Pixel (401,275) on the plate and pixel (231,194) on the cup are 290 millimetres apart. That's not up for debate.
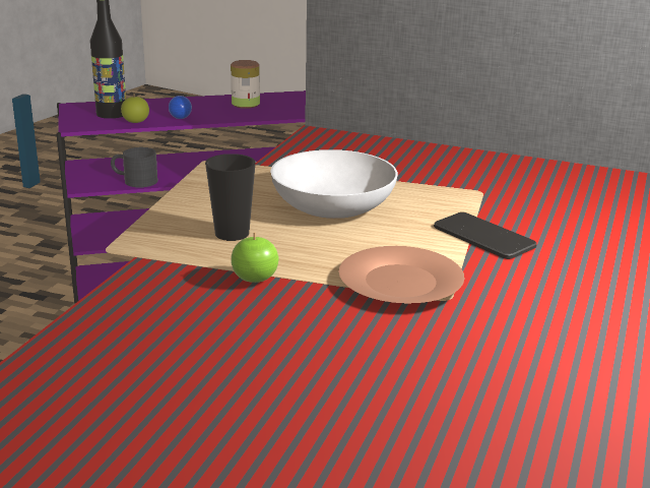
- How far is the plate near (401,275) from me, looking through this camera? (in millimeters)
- ~1376 millimetres.
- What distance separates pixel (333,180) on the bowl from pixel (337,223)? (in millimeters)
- ~145 millimetres.
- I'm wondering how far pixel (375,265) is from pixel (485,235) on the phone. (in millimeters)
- ~213 millimetres.
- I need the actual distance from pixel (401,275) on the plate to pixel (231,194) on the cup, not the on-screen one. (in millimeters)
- 290 millimetres.
